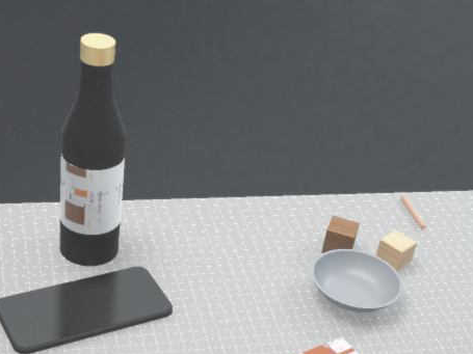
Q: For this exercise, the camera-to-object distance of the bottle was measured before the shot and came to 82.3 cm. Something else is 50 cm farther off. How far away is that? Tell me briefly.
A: That would be 132.3 cm.
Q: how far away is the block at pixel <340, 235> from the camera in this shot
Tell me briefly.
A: It's 95.2 cm away.
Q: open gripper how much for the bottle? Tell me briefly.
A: 5.8 cm
